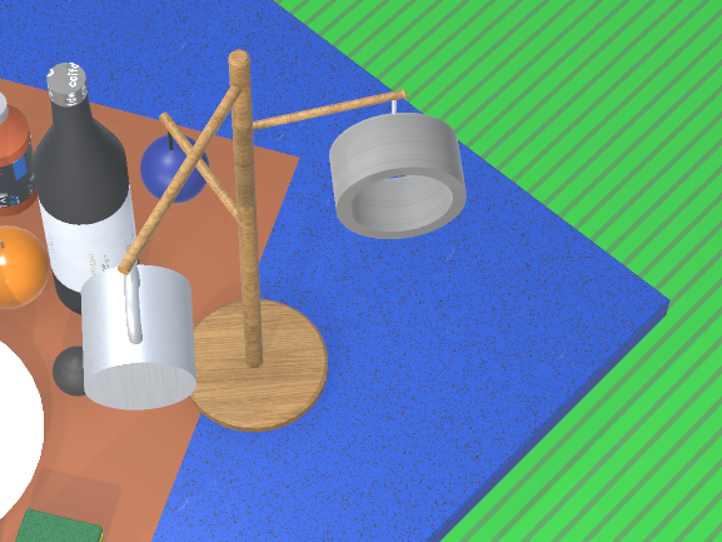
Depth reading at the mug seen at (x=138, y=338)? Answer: 1.62 meters.
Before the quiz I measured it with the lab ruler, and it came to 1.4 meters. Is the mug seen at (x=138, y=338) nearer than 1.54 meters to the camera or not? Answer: Yes.
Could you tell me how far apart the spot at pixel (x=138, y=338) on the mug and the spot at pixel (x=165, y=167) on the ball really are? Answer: 0.27 meters.
